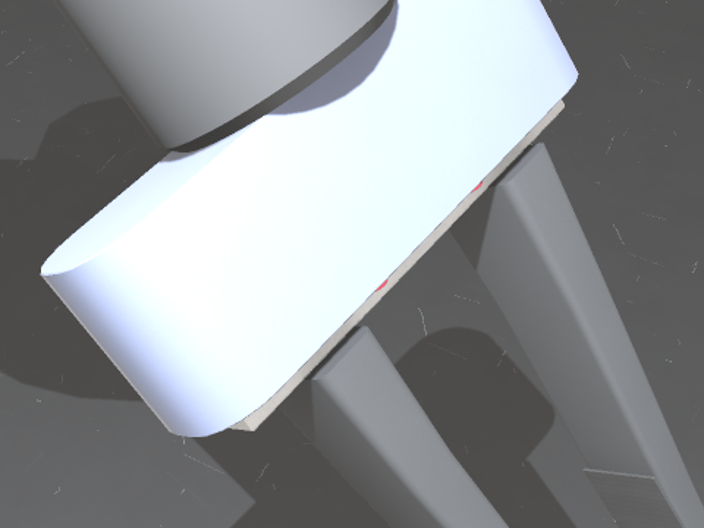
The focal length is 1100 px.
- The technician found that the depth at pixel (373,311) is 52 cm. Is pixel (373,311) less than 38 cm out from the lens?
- no
